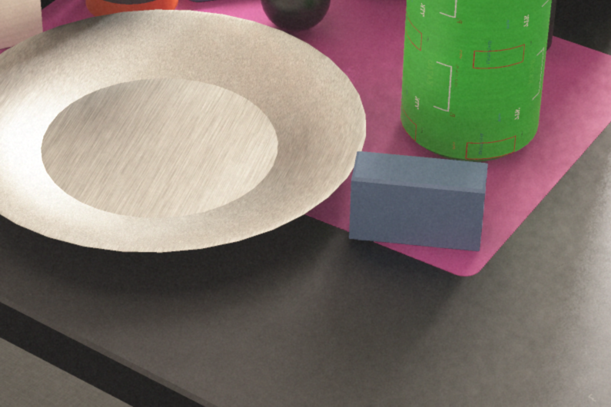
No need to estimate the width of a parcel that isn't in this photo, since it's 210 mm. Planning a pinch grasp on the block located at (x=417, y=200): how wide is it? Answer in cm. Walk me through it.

Distance from the camera ≈ 103.1 cm
Edges: (412, 244), (421, 157)
Size in the image = √((421 - 412)² + (244 - 157)²) = 87 px
Focal length ≈ 1970 px
Real size = distance from the camera · size in the image / focal length = 103.1 · 87 / 1970 = 4.6 cm
